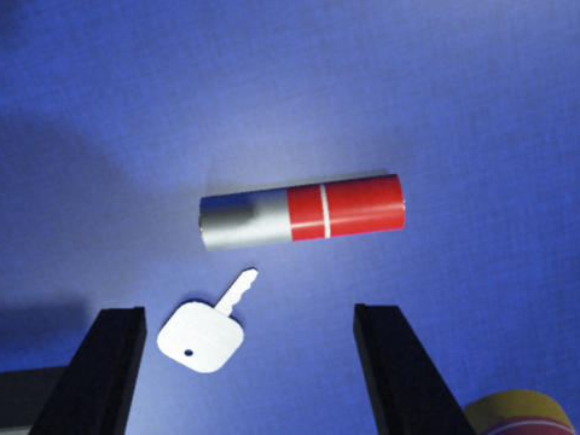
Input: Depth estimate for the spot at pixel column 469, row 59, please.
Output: ~20.5 cm
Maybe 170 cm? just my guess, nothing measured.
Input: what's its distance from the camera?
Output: ~20.5 cm
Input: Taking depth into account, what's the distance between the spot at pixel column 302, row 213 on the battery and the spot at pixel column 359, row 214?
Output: ~1.8 cm
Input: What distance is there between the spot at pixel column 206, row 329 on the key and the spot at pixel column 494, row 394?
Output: ~11.9 cm
